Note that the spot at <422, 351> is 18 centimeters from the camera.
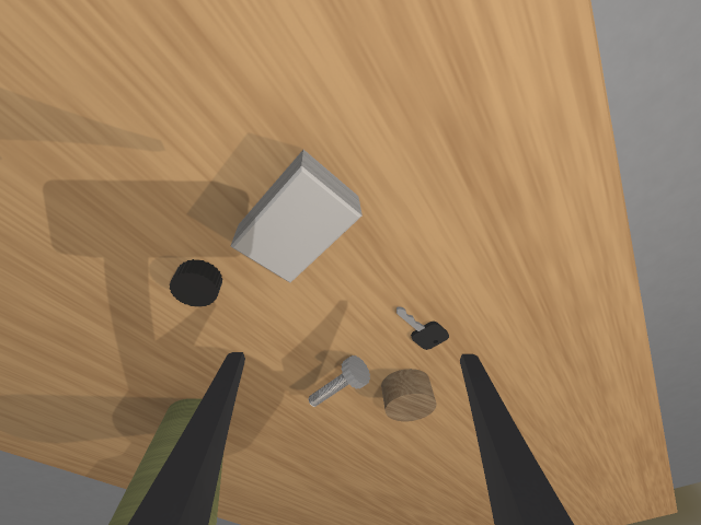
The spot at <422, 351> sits 18 centimeters from the camera.
